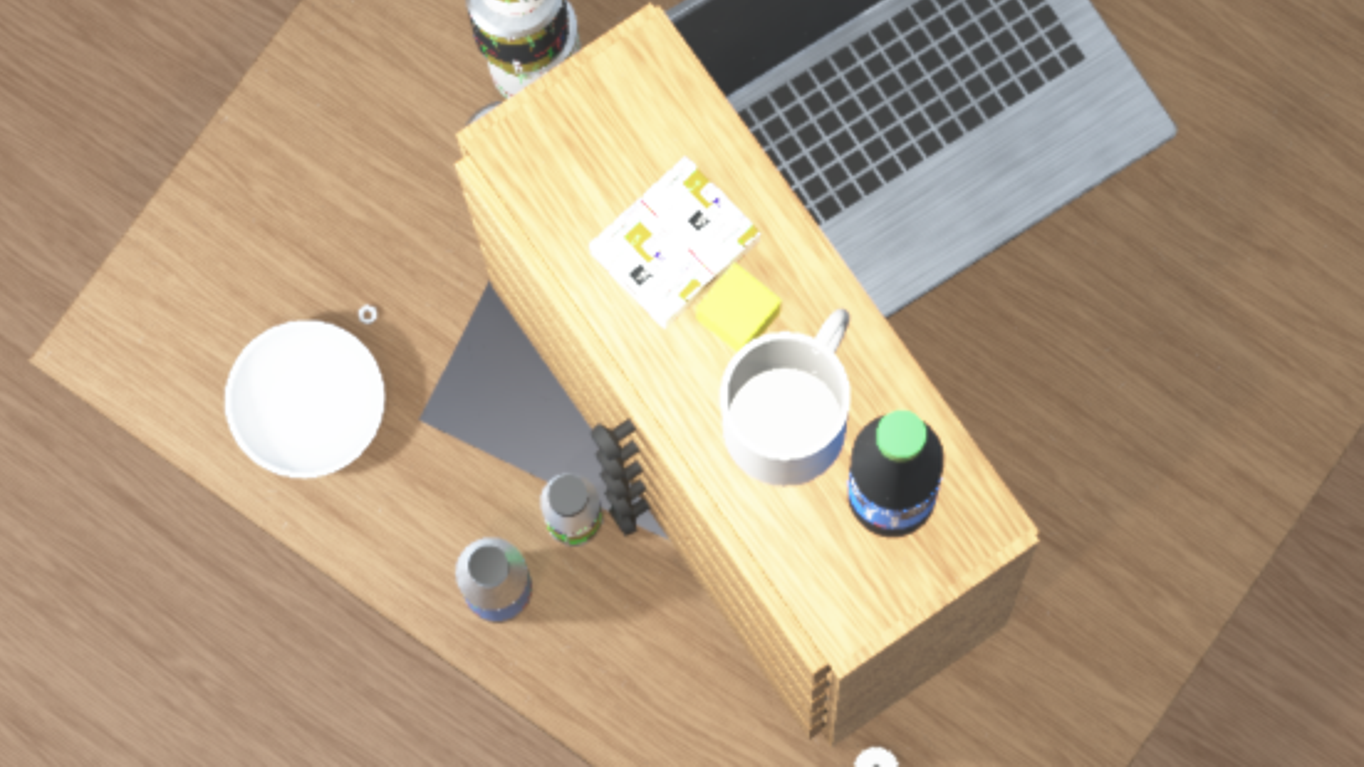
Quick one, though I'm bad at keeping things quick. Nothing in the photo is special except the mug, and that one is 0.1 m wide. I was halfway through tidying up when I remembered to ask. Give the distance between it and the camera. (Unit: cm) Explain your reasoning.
True size ~ 10.0 cm (your figure)
Opposite edges: (721, 398), (847, 398)
Apparent size = 847 - 721 = 126 px
Focal length ~ 4300 px
Distance = focal length * true size / apparent size = 4300 * 10.0 / 126 = 341.3 cm
